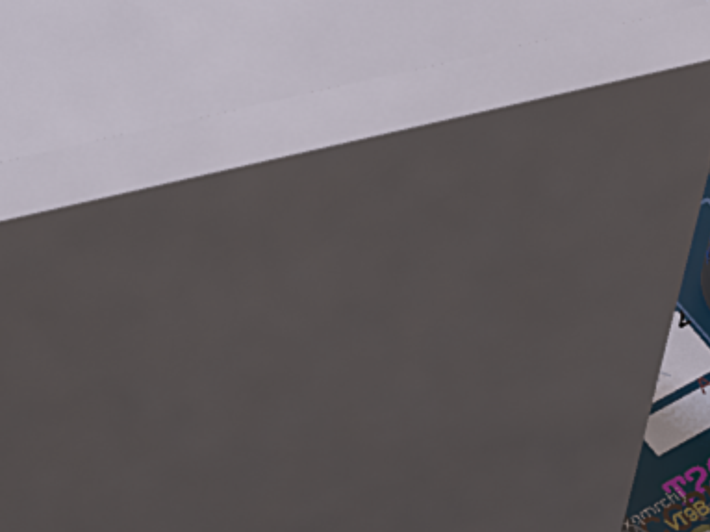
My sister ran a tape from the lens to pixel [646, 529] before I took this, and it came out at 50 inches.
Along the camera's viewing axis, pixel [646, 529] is 50 inches out.
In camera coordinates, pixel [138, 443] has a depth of 29 inches.
